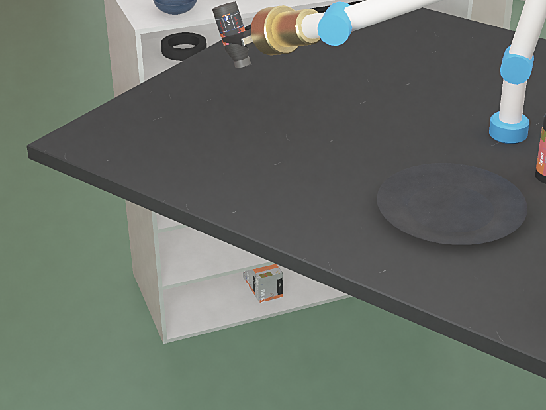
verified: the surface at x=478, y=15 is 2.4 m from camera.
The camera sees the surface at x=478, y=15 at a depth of 2.4 m.
